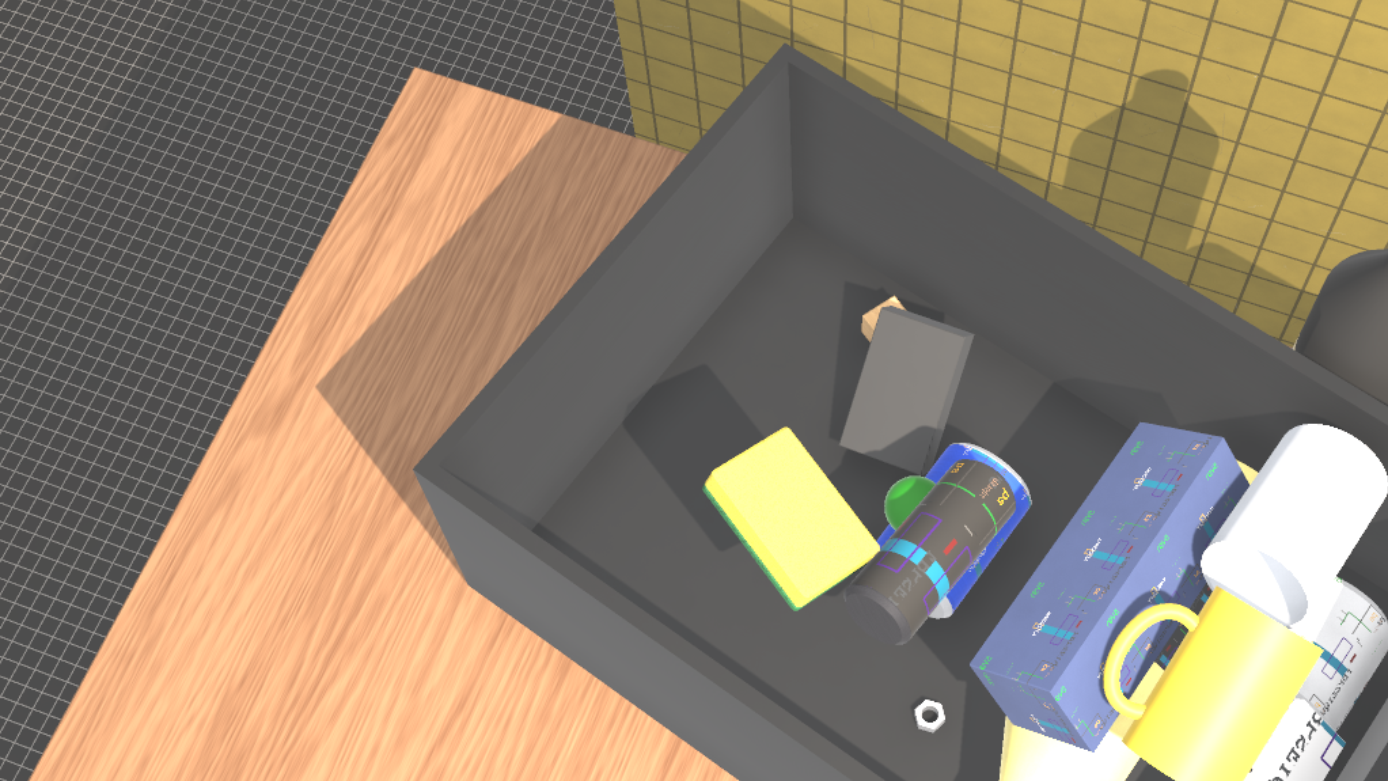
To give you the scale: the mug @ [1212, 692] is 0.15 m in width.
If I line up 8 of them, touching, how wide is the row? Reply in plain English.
That comes to 1.2 m.
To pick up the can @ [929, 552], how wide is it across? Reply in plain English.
0.07 m
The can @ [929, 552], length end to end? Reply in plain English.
0.2 m.
